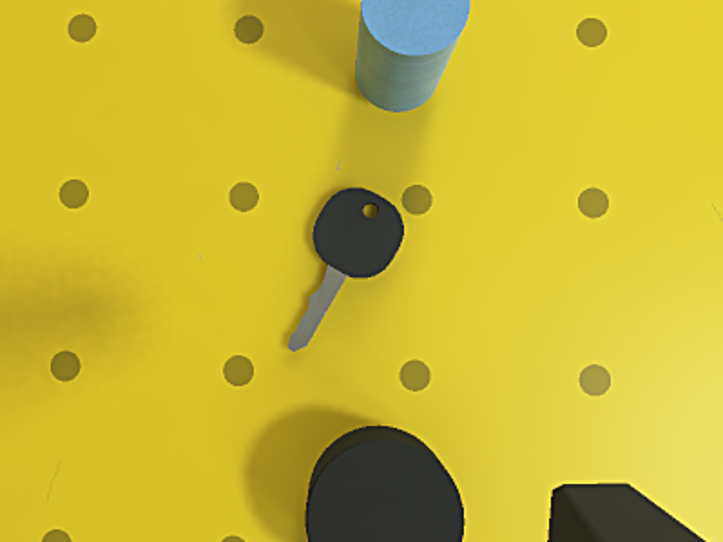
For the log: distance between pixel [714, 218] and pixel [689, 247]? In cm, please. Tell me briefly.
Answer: The Euclidean distance from pixel [714, 218] to pixel [689, 247] measures 1 cm.
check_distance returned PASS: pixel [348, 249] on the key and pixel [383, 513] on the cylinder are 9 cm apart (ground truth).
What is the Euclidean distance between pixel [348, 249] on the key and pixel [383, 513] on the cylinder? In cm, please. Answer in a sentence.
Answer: The segment joining pixel [348, 249] on the key and pixel [383, 513] on the cylinder has a length of 9 cm.
